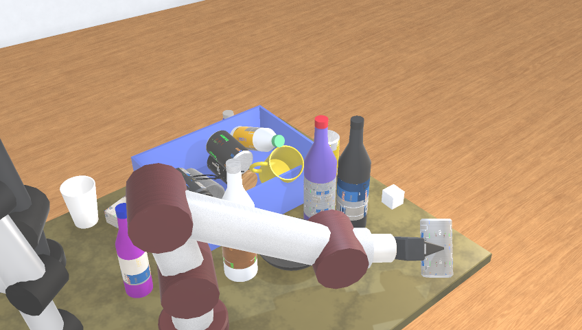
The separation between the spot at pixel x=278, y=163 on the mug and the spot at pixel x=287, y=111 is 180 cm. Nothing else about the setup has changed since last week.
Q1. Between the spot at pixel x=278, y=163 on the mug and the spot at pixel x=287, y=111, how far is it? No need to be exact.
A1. 180 cm

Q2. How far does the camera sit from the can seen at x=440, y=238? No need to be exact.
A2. Approx. 135 cm

